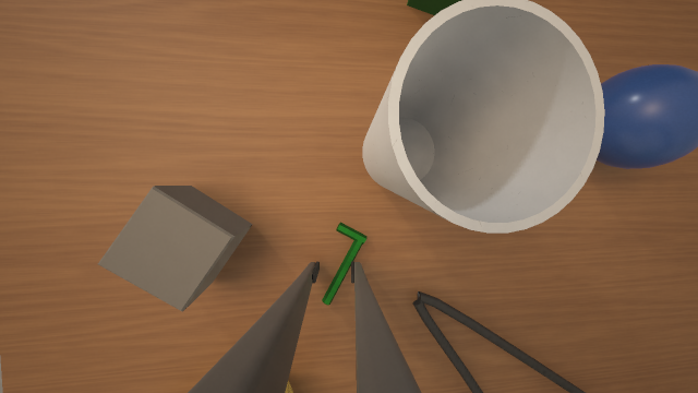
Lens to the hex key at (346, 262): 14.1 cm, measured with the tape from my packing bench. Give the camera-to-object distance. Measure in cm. Relative to the camera, the hex key at (346, 262) sits at a depth of 14.1 cm.
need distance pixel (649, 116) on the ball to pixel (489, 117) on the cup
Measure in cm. Pixel (649, 116) on the ball and pixel (489, 117) on the cup are 7.6 cm apart.
